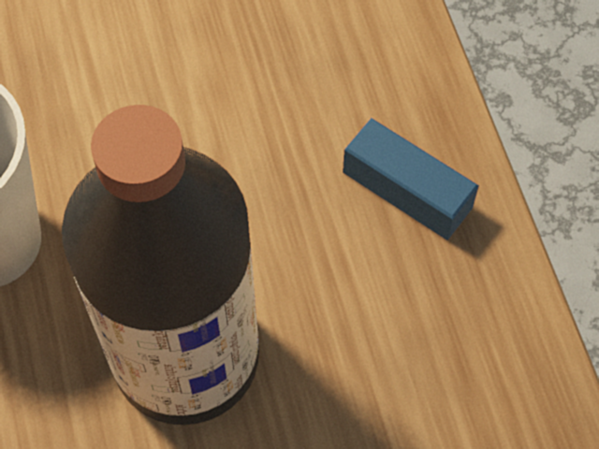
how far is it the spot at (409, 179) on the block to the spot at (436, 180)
0.5 inches
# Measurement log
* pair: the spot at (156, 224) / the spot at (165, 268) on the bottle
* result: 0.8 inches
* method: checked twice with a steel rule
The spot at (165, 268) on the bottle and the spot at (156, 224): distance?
0.8 inches
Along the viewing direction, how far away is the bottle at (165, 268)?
17.7 inches
